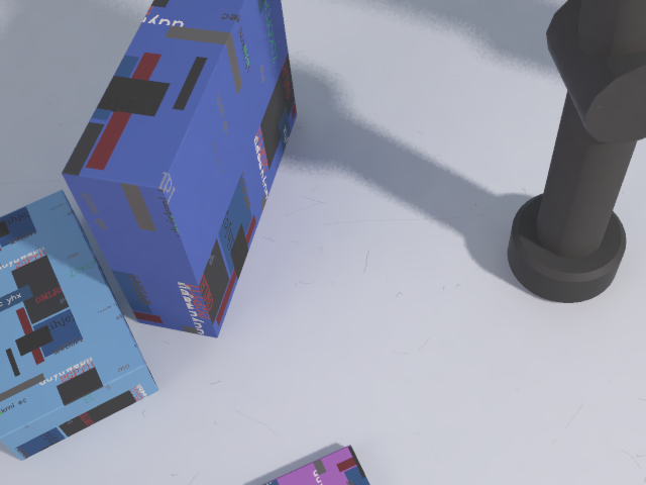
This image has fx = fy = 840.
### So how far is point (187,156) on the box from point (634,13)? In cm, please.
23.9 cm

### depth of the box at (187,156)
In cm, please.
46.7 cm

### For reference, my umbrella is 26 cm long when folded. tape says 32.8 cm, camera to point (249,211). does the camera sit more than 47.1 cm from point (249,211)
nope

